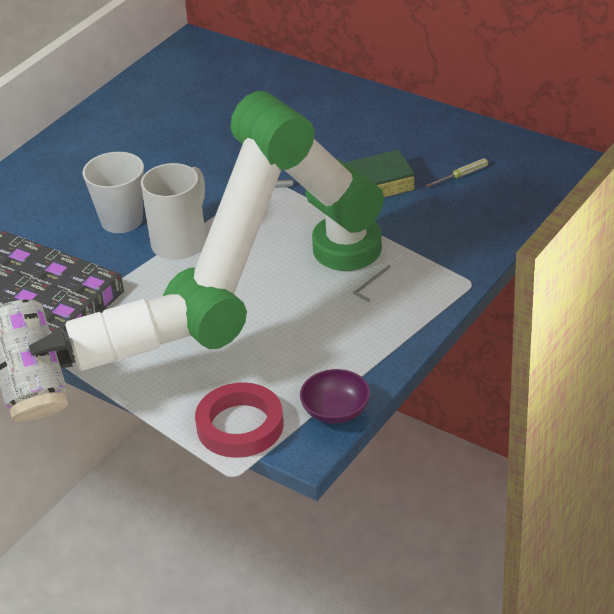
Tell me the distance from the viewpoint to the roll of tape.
1.91 metres
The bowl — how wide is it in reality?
0.09 metres
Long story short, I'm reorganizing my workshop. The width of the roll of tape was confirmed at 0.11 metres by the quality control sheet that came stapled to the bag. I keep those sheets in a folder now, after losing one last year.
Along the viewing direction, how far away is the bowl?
1.97 metres
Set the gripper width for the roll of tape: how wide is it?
0.11 metres
